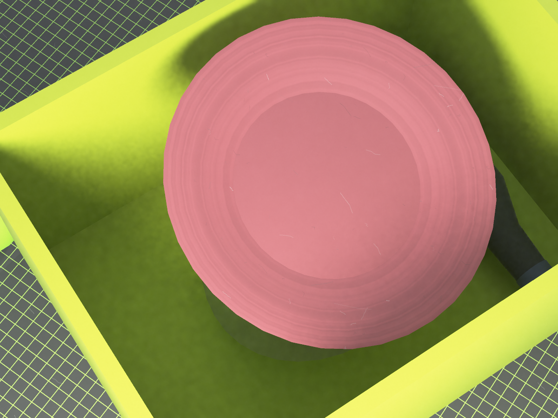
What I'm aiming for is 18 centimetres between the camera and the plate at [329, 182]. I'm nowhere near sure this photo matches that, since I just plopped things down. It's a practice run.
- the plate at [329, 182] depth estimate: 80.5 centimetres
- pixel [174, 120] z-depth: 77.3 centimetres
